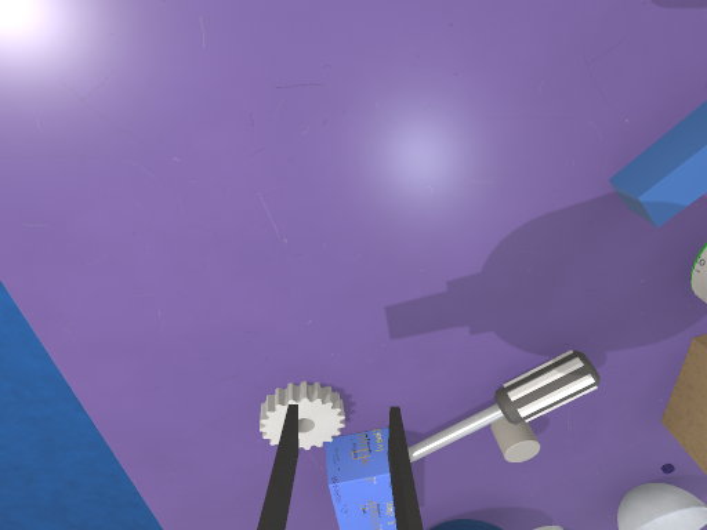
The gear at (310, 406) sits 263 millimeters from the camera.
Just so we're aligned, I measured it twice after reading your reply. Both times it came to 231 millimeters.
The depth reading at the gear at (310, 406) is 231 millimeters.
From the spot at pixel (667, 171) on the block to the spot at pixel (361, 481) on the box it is 221 millimeters.
